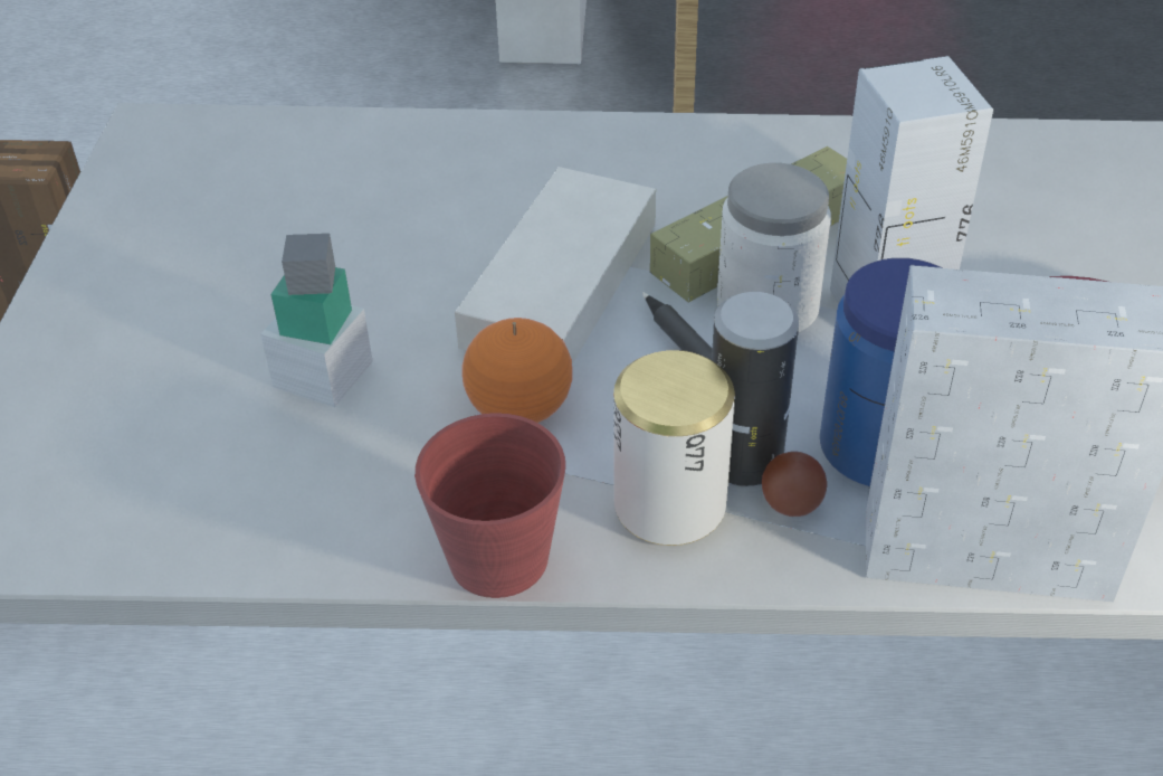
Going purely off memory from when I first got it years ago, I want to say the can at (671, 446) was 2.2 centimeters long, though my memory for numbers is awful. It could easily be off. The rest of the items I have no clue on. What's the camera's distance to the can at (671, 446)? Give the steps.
Physical size ≈ 12.6 cm
Opposite edges: (673, 350), (673, 545)
Size in the image = 545 - 350 = 195 px
Focal length ≈ 1390 px
Distance from the camera = focal length * physical size / size in the image = 1390 * 12.6 / 195 = 89.8 cm
